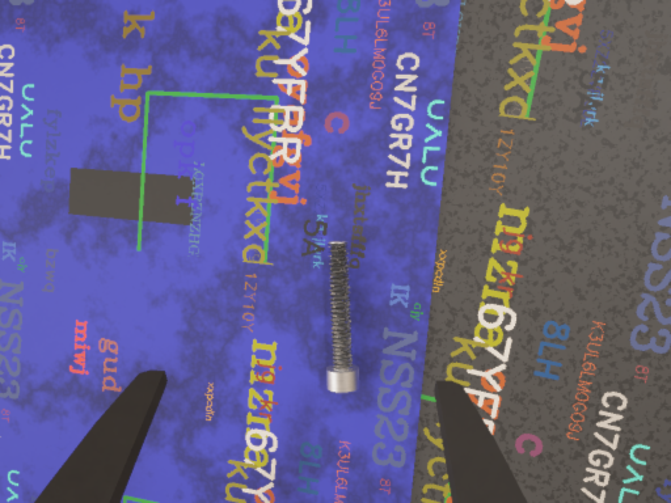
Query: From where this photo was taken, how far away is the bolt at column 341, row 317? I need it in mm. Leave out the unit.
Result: 227
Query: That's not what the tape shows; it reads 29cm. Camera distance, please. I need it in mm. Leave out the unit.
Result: 290
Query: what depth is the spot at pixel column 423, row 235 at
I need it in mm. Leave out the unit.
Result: 292
